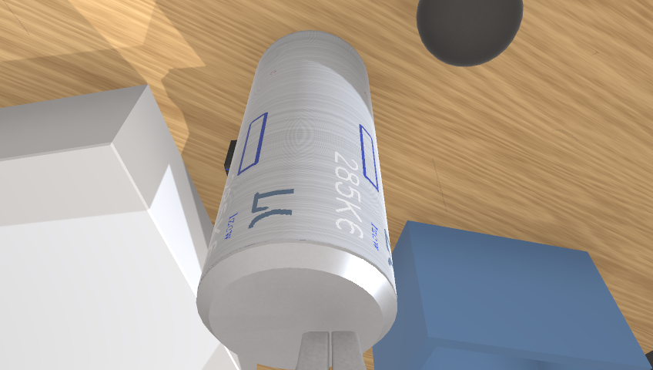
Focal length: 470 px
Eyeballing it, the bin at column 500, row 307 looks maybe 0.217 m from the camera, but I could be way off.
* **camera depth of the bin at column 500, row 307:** 0.248 m
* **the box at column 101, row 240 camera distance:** 0.224 m
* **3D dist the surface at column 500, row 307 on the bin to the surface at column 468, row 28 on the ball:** 0.149 m
